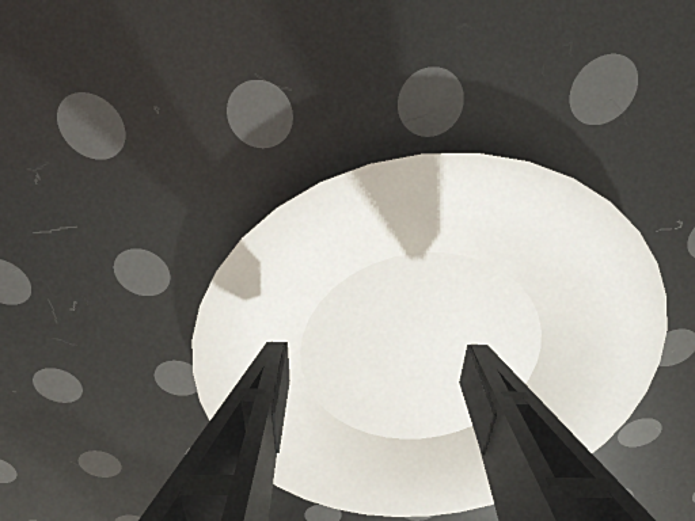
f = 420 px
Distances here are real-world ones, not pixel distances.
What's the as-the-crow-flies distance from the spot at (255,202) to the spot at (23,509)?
Close to 7.3 in.
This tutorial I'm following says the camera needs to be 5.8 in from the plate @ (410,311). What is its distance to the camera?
That's 5.3 in.
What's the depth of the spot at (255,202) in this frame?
I'd estimate 4.8 in.
